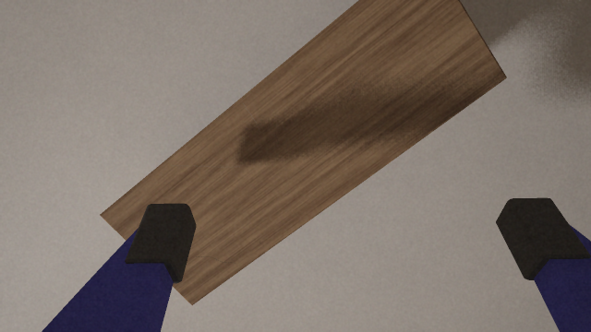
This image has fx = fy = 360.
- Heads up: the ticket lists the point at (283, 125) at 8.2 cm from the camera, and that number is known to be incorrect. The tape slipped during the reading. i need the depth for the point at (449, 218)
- 16.8 cm
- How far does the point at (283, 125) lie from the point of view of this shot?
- 10.6 cm
